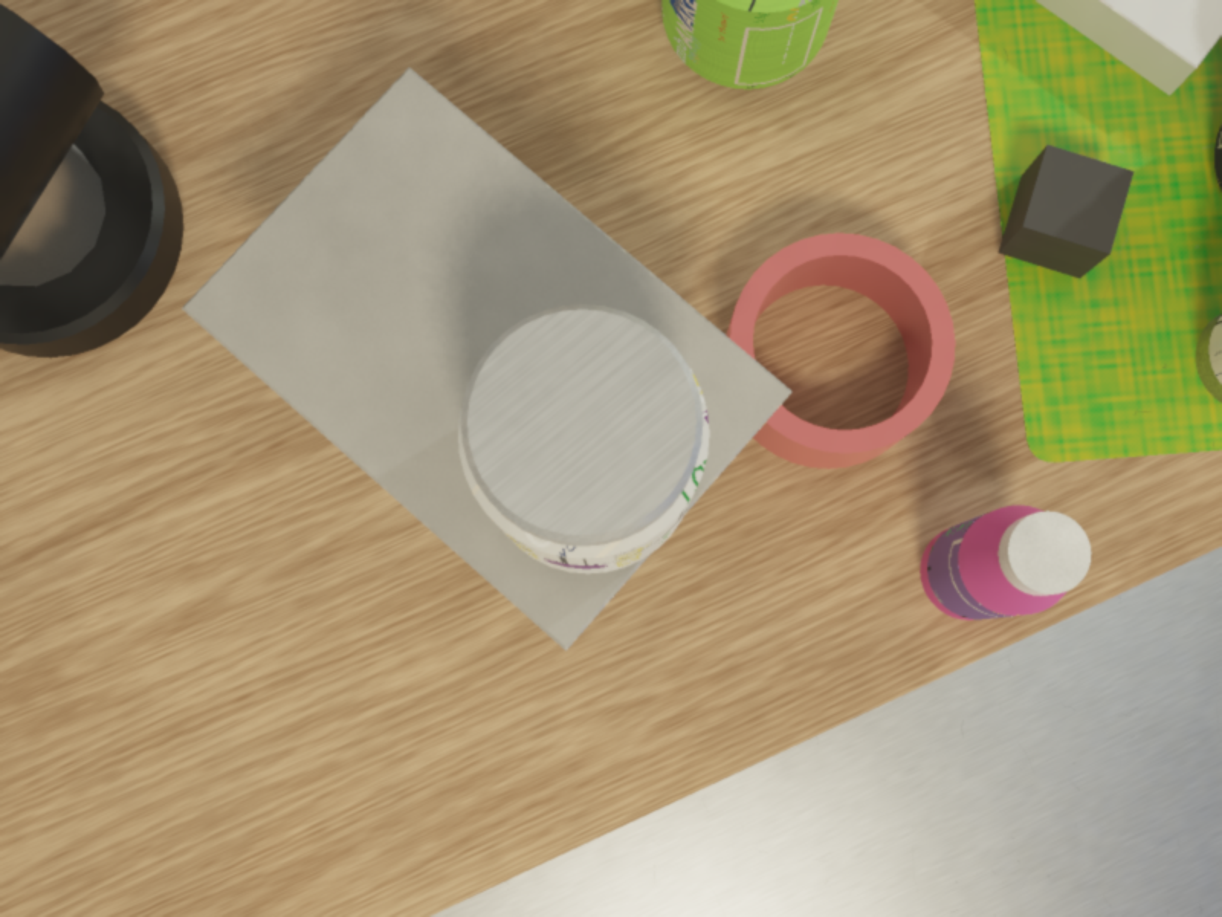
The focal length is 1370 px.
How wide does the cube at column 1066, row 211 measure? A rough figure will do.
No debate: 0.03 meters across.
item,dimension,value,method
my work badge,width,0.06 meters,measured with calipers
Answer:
0.03 meters
